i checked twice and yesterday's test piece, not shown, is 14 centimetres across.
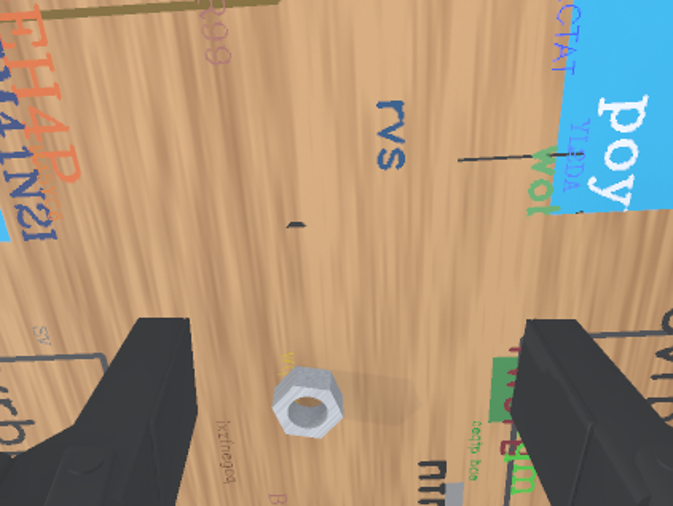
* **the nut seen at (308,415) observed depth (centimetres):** 19.8
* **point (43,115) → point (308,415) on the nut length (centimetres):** 11.6
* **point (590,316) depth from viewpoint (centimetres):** 18.6
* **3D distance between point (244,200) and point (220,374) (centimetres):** 6
